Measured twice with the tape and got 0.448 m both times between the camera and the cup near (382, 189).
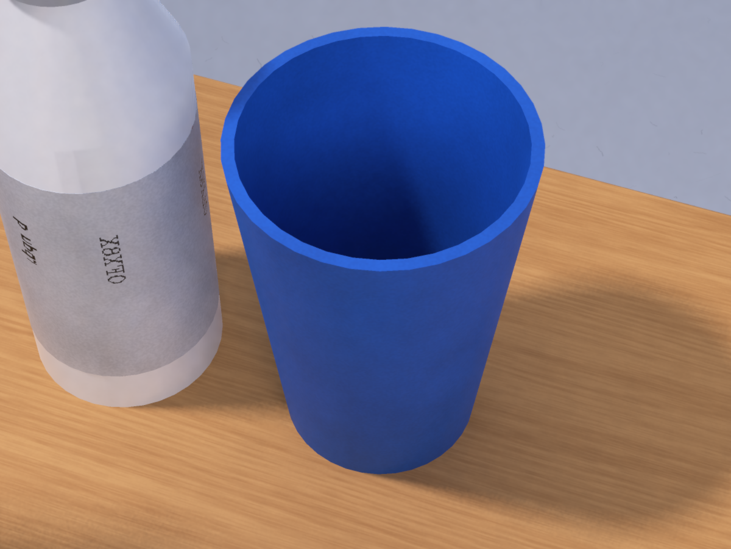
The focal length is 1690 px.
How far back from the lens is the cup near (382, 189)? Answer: 0.448 m.
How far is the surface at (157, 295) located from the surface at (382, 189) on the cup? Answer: Approx. 0.065 m.
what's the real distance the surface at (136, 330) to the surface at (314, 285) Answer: Approx. 0.081 m.
